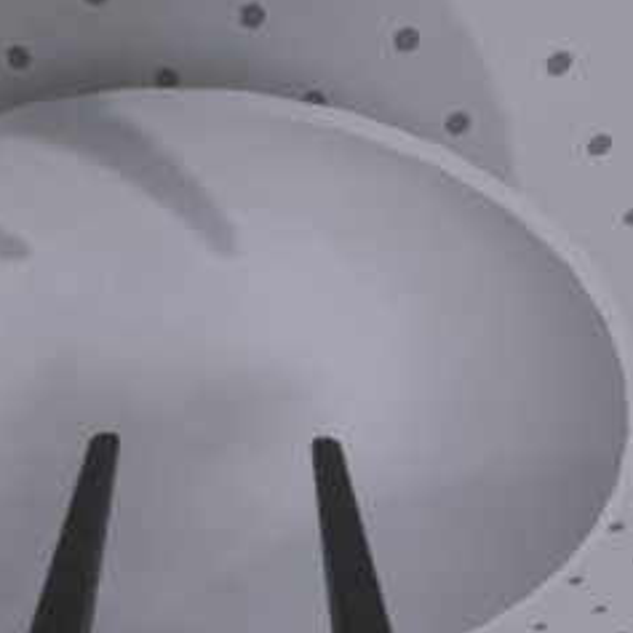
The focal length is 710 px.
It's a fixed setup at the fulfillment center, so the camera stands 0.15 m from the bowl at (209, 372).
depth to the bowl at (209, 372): 0.15 m
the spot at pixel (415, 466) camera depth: 0.166 m
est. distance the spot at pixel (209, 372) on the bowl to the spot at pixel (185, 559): 0.06 m
